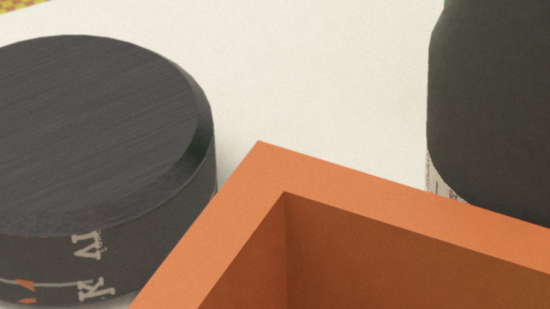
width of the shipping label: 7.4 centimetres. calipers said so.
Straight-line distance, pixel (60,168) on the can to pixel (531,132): 18.9 centimetres.
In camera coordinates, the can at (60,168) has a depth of 54 centimetres.
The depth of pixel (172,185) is 53.8 centimetres.
